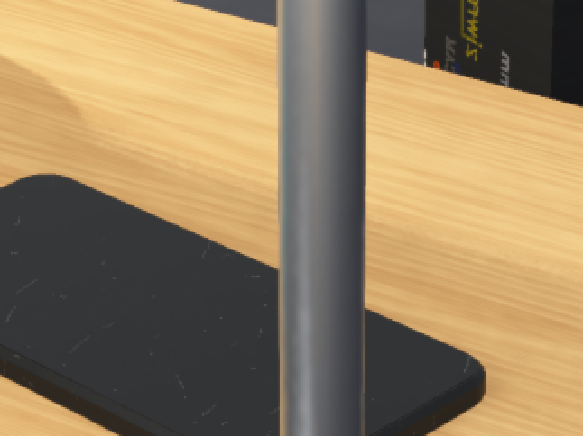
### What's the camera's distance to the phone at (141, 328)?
About 73cm

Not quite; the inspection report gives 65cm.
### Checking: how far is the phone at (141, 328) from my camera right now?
65cm

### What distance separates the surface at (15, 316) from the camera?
About 65cm

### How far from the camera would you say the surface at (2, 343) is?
About 64cm

